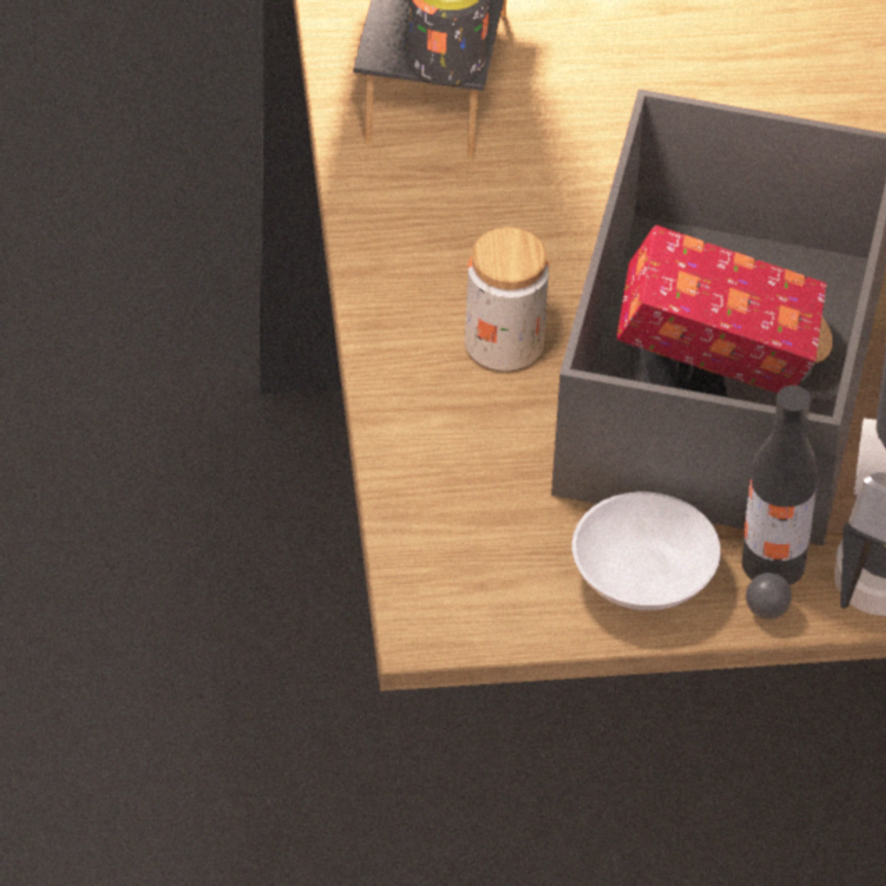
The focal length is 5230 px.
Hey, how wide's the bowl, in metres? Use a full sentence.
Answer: The true width of the bowl is 0.13 m.
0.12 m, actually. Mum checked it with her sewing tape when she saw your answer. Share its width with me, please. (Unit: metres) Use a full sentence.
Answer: The width across the bowl works out to 0.12 m.
